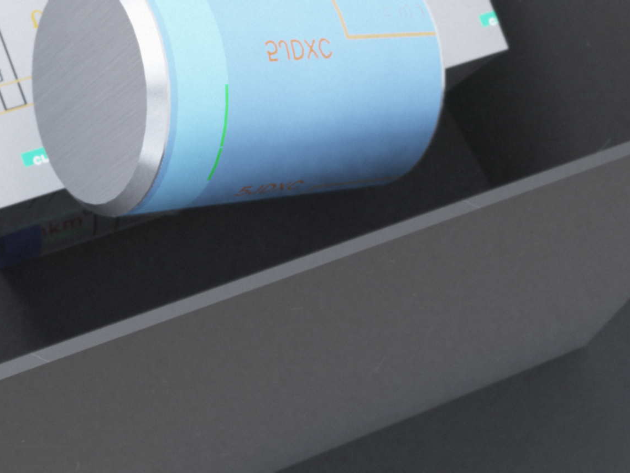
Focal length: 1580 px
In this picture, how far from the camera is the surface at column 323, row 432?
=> 24.4 inches
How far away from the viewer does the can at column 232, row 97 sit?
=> 17.4 inches
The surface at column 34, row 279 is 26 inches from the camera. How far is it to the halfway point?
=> 13 inches
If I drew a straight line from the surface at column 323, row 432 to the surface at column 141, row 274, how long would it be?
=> 4.3 inches
